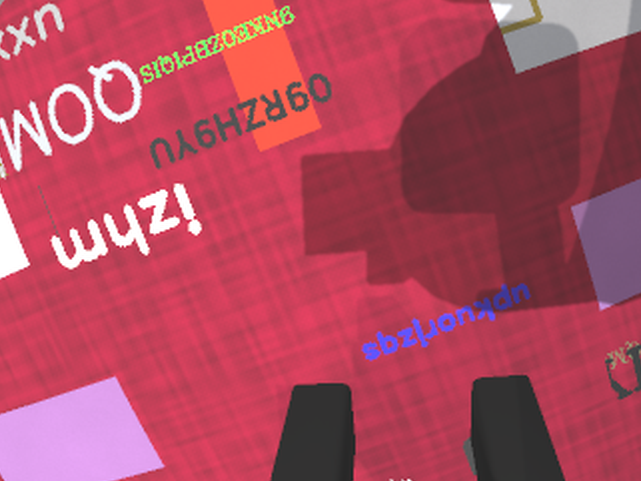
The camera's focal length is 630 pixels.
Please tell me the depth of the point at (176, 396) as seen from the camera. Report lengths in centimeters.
approx. 16.1 cm

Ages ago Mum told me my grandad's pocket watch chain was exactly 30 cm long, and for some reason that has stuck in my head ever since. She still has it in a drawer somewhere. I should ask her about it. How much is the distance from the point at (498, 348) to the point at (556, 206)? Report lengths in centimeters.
approx. 3.9 cm

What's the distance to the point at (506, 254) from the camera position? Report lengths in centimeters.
approx. 15 cm

